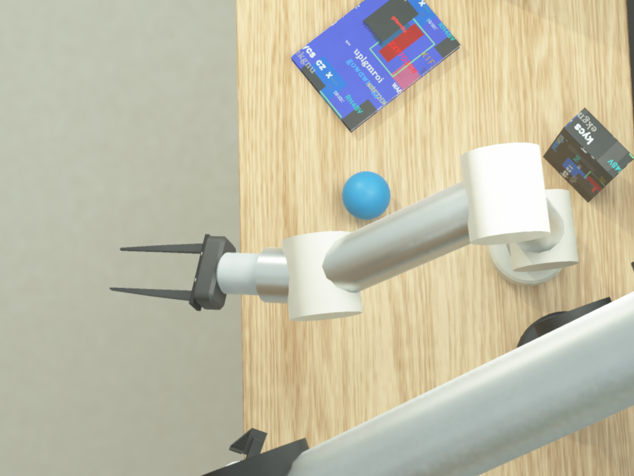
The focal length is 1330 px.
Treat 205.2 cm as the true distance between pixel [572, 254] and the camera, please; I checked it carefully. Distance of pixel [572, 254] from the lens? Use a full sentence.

The camera sees pixel [572, 254] at a depth of 205.2 cm.

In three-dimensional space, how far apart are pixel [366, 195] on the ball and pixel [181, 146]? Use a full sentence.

Pixel [366, 195] on the ball and pixel [181, 146] are 120.6 cm apart.

